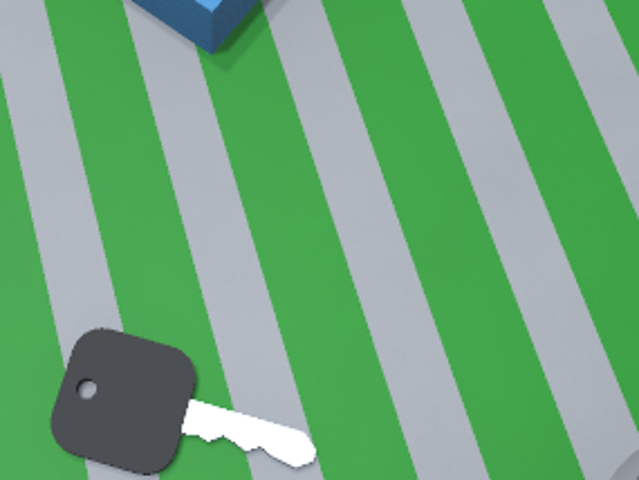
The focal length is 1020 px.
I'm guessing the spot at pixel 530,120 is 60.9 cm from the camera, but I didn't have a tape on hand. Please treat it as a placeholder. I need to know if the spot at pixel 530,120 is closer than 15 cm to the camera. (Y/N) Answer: N
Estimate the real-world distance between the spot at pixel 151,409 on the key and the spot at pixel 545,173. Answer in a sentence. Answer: From the spot at pixel 151,409 on the key to the spot at pixel 545,173 it is 9.8 cm.
